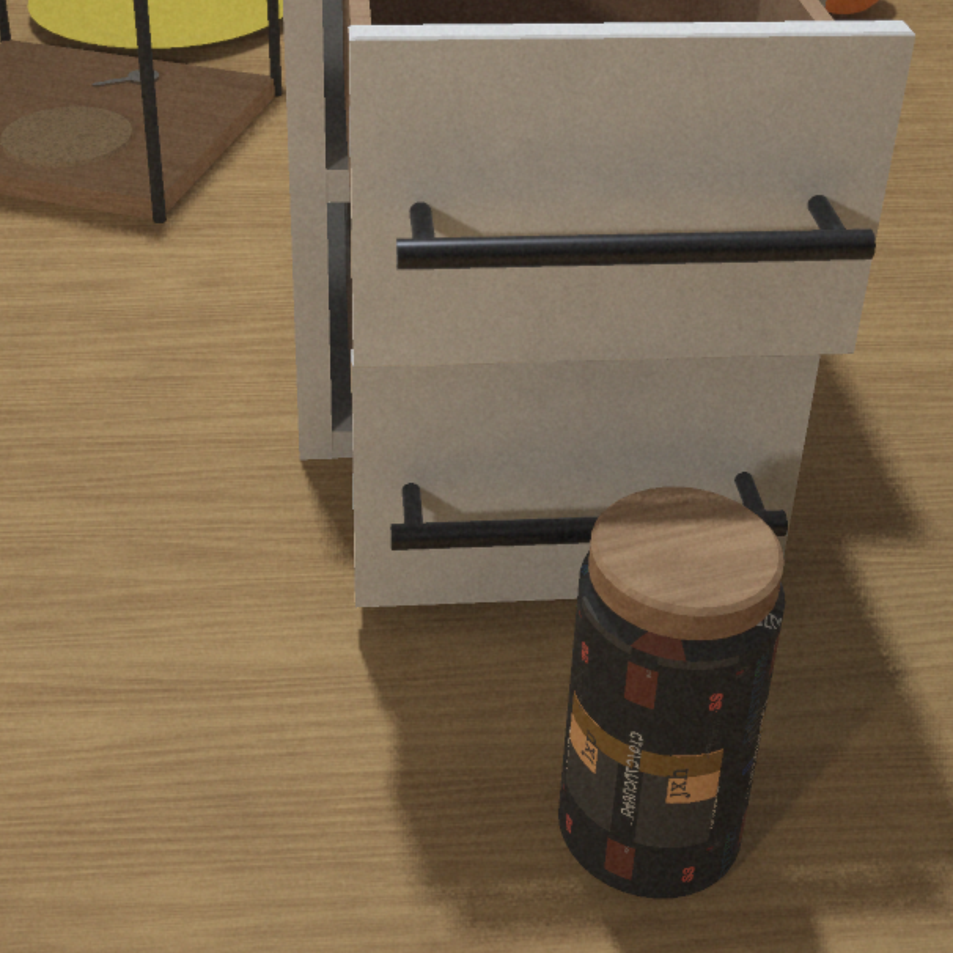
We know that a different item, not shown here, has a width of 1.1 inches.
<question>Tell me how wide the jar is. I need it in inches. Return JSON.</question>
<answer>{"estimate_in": 2.8}</answer>
